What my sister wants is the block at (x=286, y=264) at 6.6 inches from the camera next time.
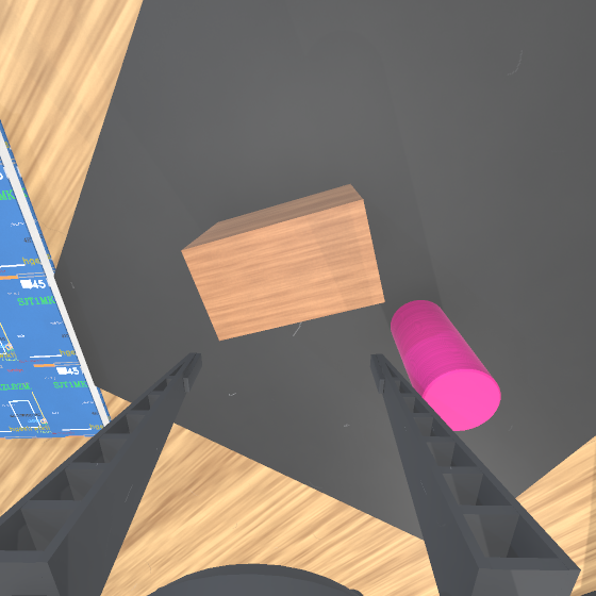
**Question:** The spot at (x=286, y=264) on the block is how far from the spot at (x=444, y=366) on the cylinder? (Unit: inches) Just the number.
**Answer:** 3.1

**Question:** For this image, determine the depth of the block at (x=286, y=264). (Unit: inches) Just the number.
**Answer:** 5.8

